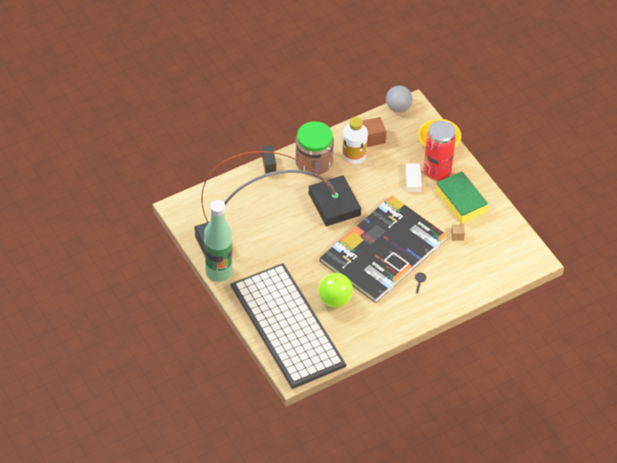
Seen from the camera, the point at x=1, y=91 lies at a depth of 6.1 m.
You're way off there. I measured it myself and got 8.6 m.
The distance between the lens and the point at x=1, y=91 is 8.6 m.
